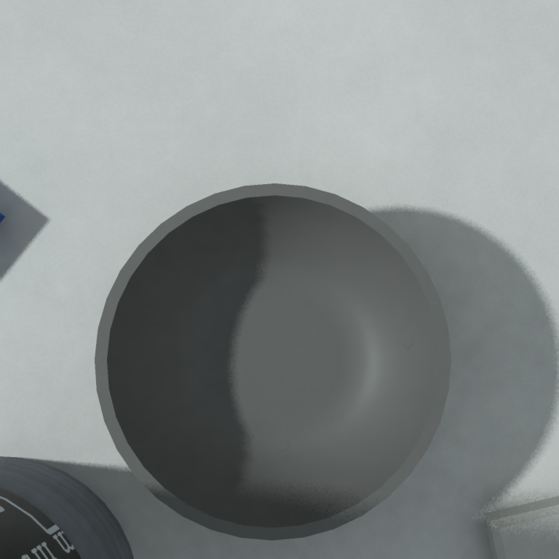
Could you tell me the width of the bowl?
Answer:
87 millimetres
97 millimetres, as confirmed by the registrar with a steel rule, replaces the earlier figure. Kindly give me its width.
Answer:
97 millimetres
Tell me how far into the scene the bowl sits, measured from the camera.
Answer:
294 millimetres
